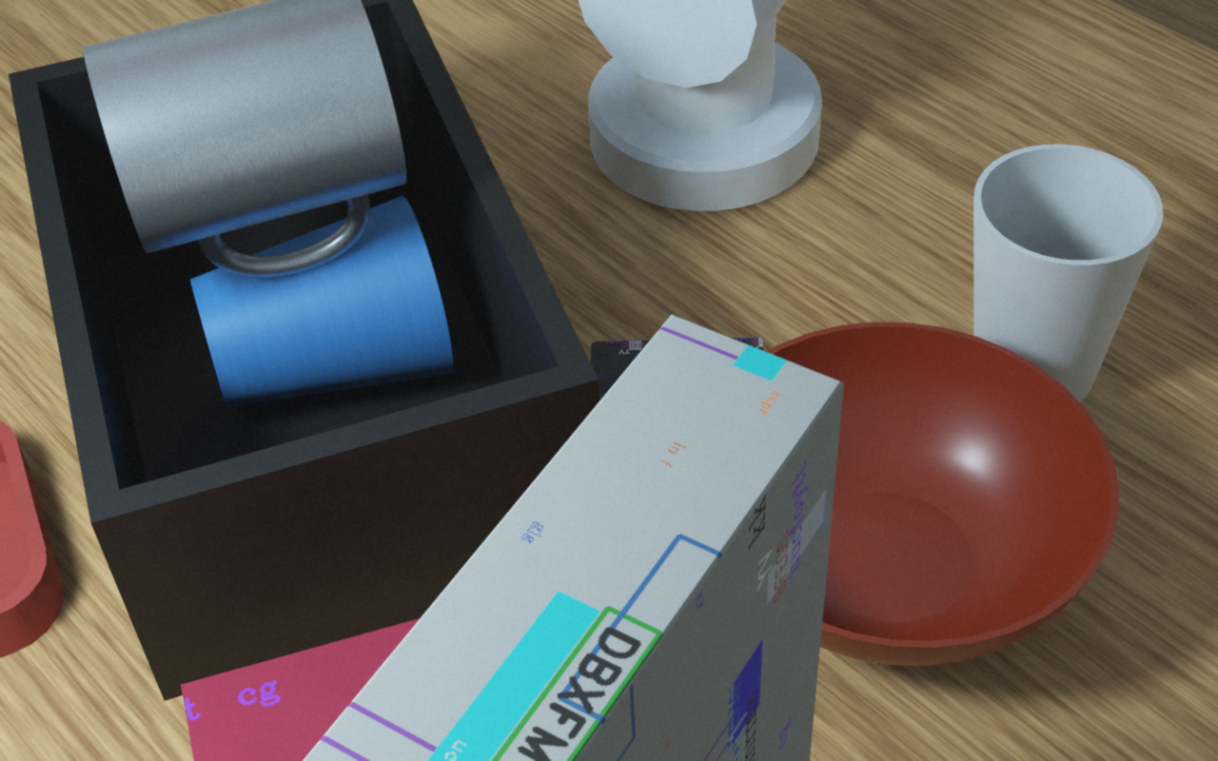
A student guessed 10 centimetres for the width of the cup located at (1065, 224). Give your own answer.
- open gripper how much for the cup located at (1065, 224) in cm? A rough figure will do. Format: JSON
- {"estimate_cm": 8}
